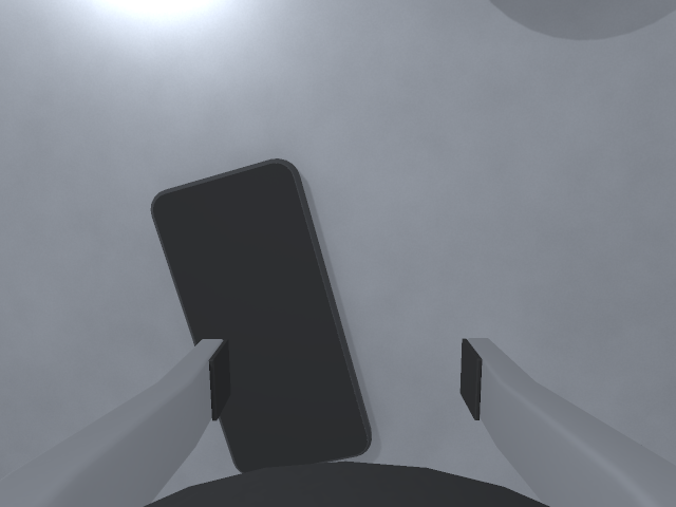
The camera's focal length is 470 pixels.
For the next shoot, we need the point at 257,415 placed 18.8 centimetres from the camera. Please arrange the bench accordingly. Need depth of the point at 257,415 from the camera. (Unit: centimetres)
around 23 centimetres
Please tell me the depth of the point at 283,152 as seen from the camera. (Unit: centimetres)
around 21.5 centimetres
